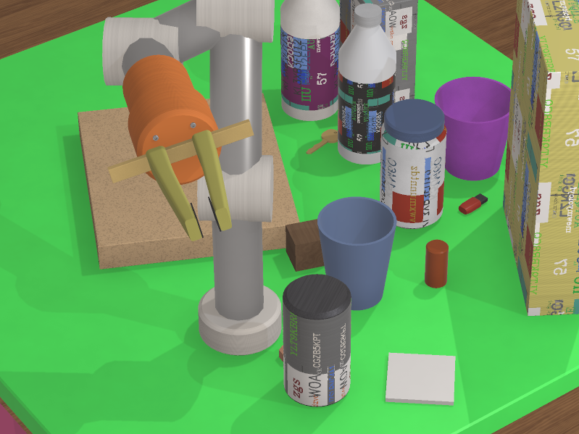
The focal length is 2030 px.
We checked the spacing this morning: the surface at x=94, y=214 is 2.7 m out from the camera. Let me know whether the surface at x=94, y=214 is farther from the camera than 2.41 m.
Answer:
Yes.
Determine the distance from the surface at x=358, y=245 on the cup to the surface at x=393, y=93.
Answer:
0.36 m
